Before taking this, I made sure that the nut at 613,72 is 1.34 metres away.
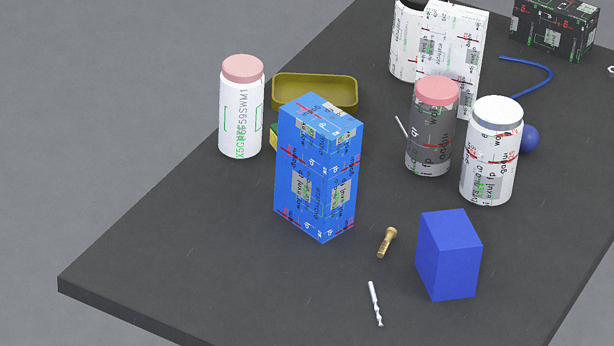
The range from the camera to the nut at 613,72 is 1.34 metres.
